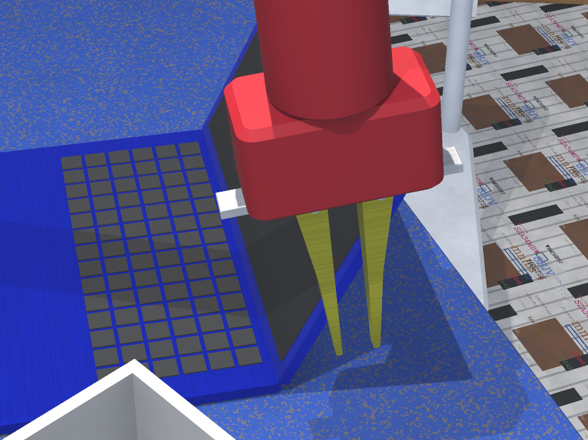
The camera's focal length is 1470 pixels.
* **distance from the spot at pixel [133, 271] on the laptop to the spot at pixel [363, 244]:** 33.7 cm
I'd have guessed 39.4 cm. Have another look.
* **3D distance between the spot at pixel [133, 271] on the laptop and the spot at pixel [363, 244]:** 33.7 cm
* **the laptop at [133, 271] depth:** 107.8 cm
